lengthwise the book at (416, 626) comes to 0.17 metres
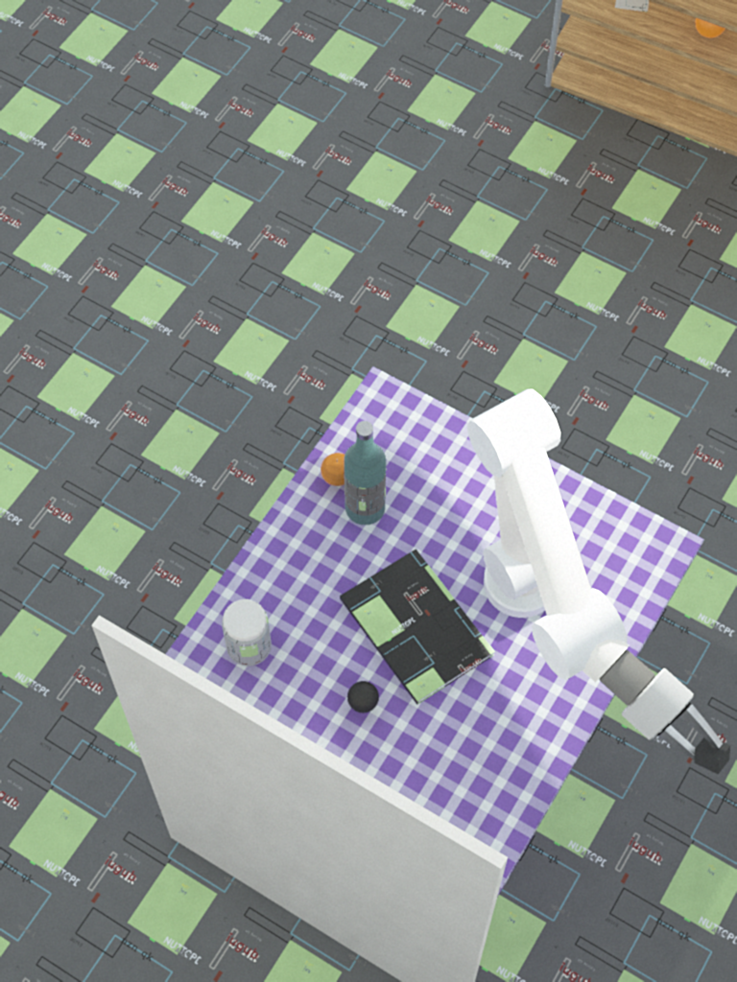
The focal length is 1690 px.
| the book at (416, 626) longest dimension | 0.17 metres |
